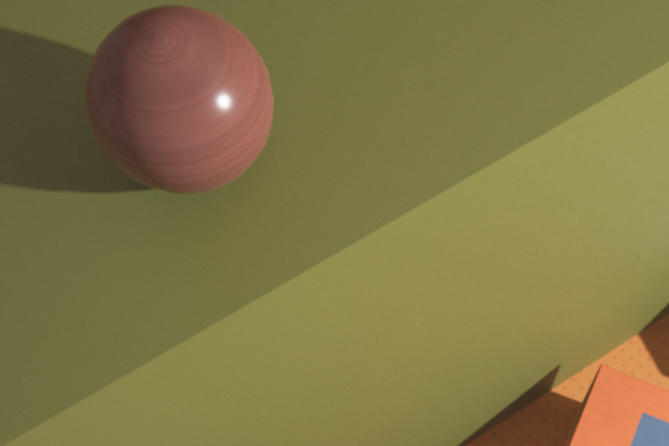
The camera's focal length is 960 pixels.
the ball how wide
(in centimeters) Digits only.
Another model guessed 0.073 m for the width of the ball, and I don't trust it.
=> 5.4
